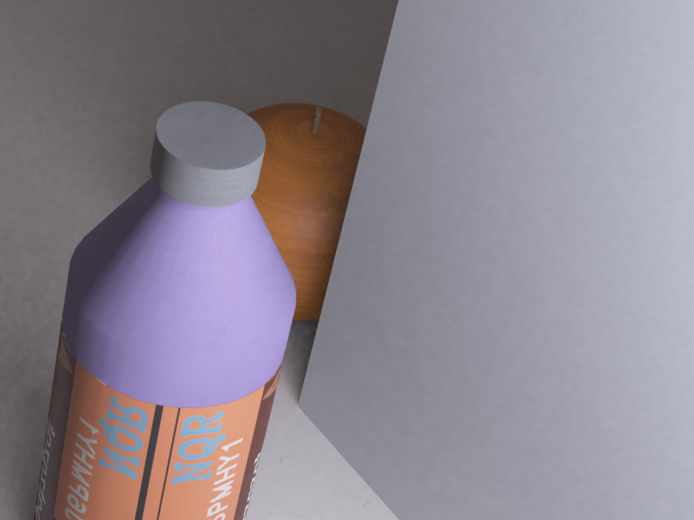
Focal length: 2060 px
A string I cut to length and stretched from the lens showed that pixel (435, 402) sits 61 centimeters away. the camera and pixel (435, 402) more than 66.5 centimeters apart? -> no
